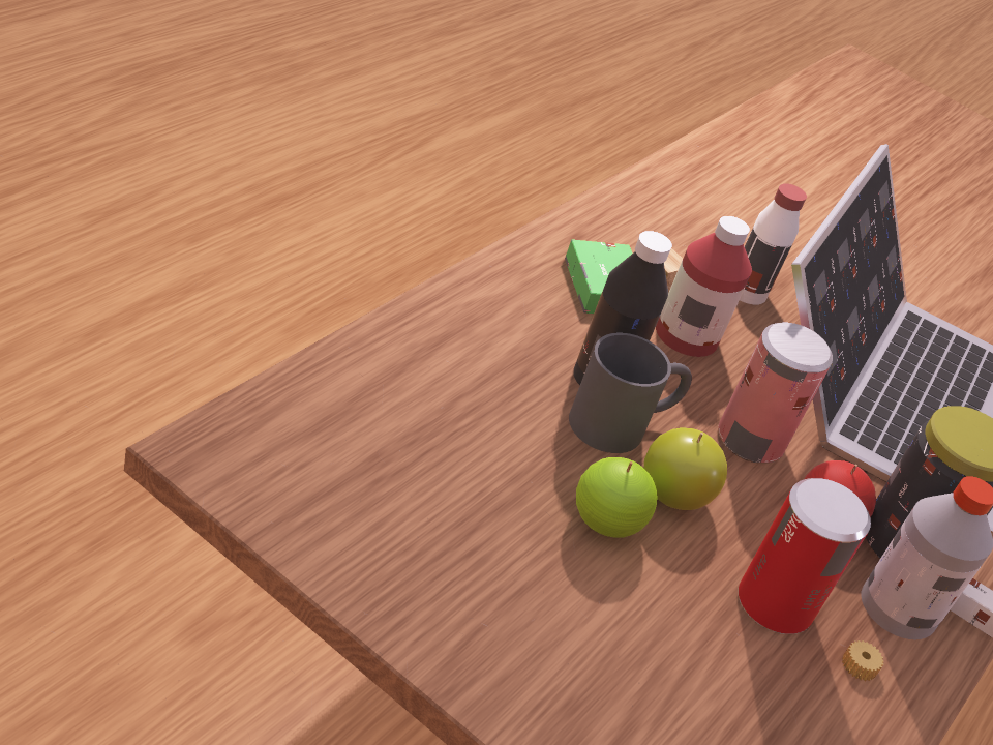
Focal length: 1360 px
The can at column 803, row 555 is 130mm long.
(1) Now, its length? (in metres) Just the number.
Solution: 0.13
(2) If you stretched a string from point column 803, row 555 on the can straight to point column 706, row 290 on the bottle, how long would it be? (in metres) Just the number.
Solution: 0.34
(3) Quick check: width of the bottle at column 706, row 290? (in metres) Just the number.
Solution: 0.063
